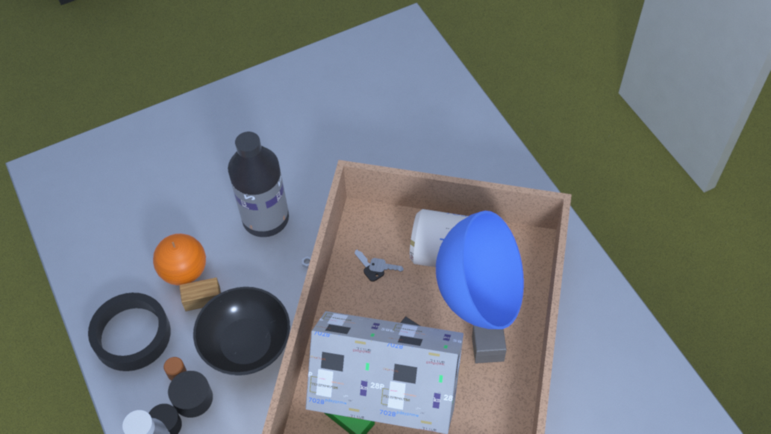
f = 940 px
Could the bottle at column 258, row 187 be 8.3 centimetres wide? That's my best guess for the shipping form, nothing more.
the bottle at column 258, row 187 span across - 6.1 centimetres
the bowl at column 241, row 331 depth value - 116.5 centimetres
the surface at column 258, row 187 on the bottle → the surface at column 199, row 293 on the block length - 15.3 centimetres
